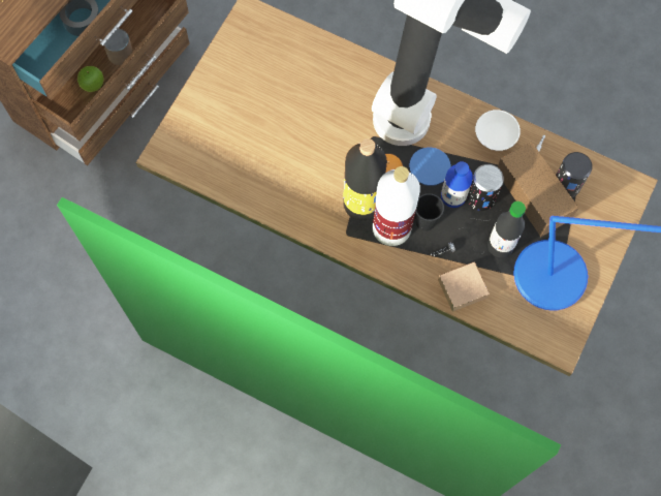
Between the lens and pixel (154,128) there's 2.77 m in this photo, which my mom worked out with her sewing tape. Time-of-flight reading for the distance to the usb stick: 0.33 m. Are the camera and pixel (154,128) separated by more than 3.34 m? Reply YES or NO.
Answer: NO
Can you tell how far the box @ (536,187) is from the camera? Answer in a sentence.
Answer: The box @ (536,187) sits 1.9 m from the camera.
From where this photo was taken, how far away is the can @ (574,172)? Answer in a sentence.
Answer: Along the camera's viewing axis, the can @ (574,172) is 1.87 m out.
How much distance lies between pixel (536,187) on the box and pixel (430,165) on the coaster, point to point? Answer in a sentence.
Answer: Going straight from pixel (536,187) on the box to pixel (430,165) on the coaster covers 0.2 m.
